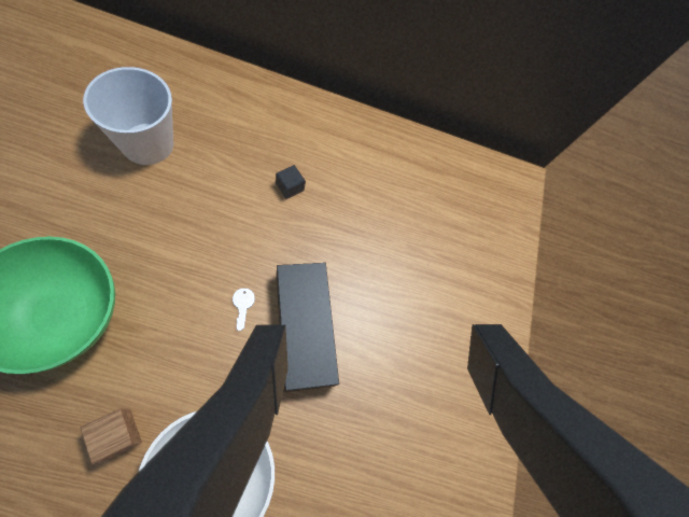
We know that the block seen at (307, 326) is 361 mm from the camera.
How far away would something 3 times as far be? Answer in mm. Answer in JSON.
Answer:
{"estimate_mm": 1083}
